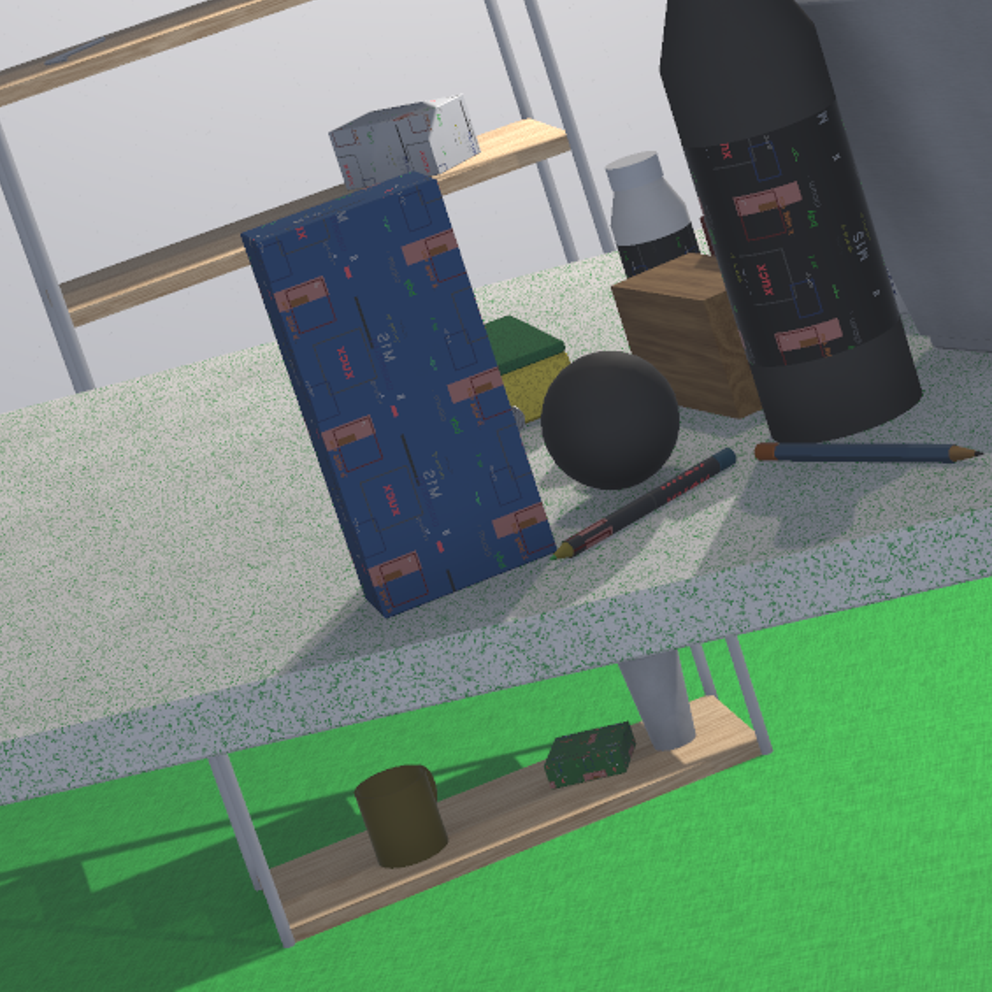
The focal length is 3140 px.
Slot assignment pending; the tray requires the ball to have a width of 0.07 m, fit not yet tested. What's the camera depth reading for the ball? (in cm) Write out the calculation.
Actual size ~ 6.5 cm
Endpoints: (541, 420), (678, 420)
Size in the image = 678 - 541 = 137 px
Depth = focal length * actual size / size in the image = 3140 * 6.5 / 137 = 149.0 cm
